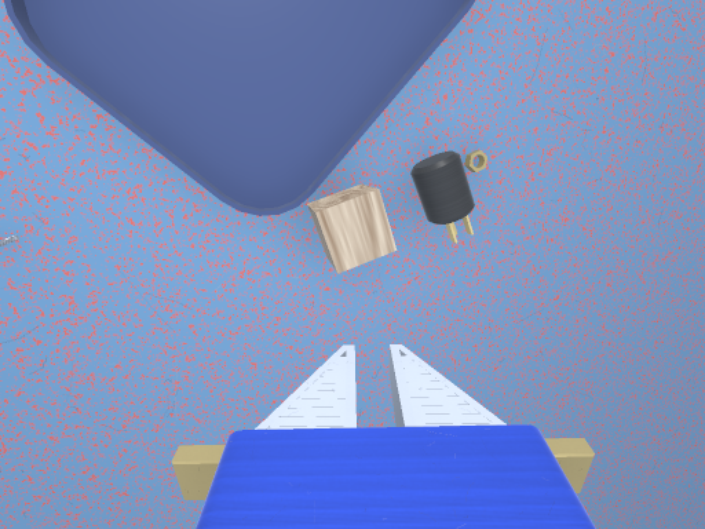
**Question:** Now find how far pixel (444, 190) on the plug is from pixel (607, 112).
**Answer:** 15.8 cm.

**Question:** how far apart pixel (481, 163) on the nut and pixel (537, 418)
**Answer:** 25.3 cm.

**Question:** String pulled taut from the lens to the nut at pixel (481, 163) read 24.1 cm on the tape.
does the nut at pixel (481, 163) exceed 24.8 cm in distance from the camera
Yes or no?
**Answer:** No.

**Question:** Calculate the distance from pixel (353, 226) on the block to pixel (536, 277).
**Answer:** 17.1 cm.

